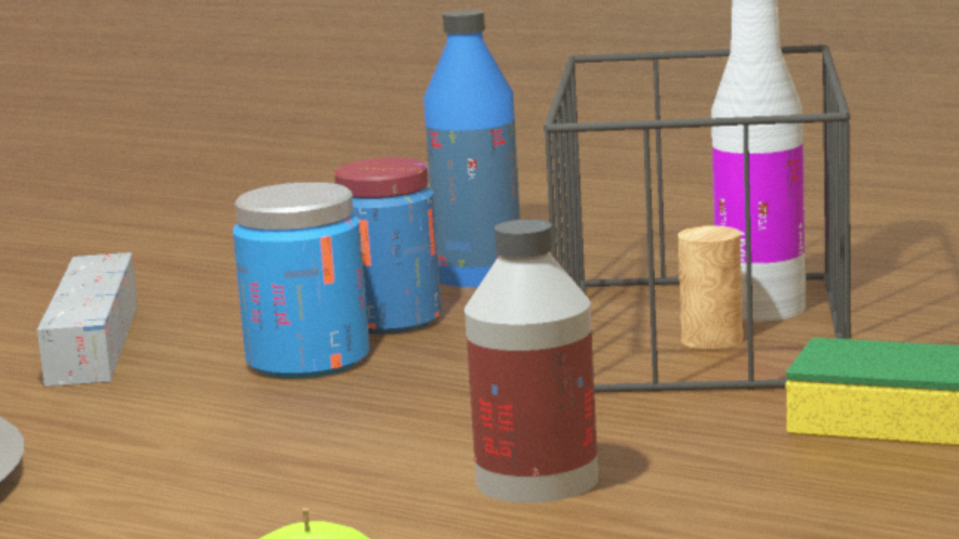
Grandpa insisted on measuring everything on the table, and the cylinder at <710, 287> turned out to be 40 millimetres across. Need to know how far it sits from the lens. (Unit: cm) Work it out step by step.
Real span = 4.0 cm (as stated)
Endpoints: (681, 288), (742, 286)
Apparent span = √((742 - 681)² + (288 - 286)²) = 61 px
Focal length ≈ 2100 px
Distance from the camera = focal length · real span / apparent span = 2100 · 4.0 / 61 = 137.7 cm
